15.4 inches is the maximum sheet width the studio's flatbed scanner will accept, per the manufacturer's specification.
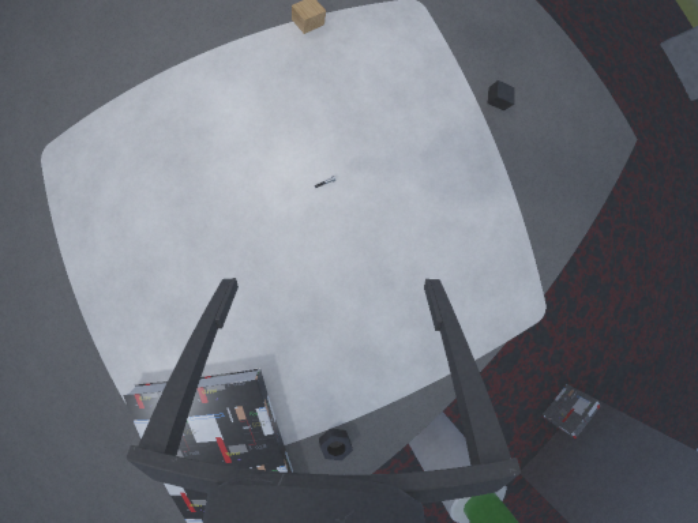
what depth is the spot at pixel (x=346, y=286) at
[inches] 12.7 inches.
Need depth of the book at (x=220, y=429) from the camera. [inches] 11.1 inches.
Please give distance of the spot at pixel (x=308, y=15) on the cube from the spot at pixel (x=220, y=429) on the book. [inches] 17.1 inches.
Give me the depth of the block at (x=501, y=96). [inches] 12.2 inches.
